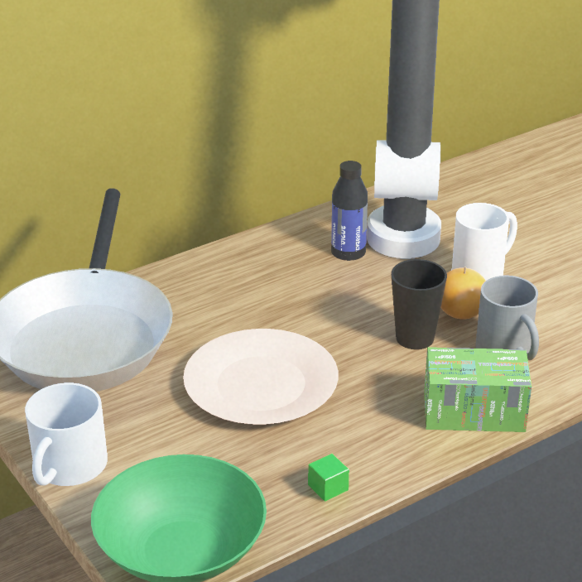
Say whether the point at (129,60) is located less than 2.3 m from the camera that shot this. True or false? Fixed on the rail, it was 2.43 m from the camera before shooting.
false
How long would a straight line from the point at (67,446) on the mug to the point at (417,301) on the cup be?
~0.57 m
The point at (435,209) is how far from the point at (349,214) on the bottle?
~0.25 m
